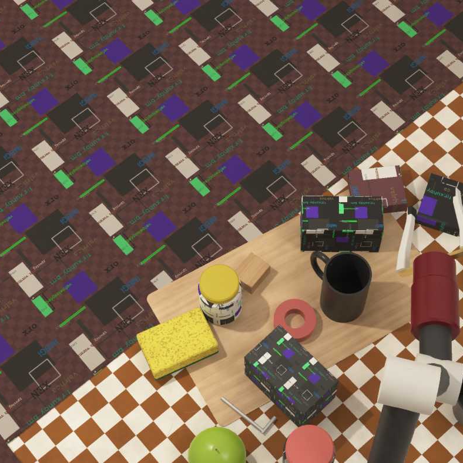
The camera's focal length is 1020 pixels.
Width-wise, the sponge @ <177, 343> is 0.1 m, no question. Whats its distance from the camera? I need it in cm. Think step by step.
True size ≈ 10.0 cm (given)
Opposite edges: (167, 320), (188, 365)
Size in pixels = √((188 − 167)² + (365 − 320)²) = 50 px
Distance = focal length × true size / size in pixels = 1020 × 10.0 / 50 = 204.0 cm
